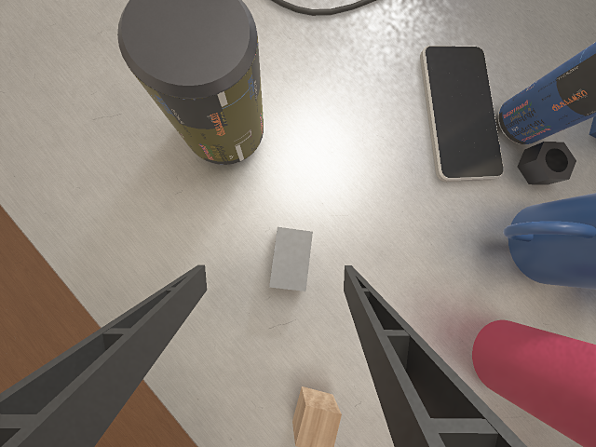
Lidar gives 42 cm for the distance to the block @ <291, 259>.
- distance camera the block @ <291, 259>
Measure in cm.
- 42 cm
